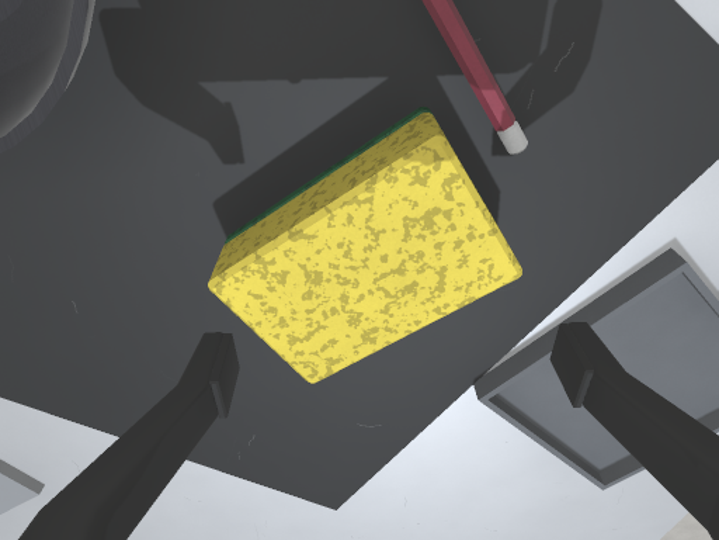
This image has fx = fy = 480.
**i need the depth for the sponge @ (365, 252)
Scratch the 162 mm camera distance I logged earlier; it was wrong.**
Approx. 151 mm.

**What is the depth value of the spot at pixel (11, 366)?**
Approx. 217 mm.

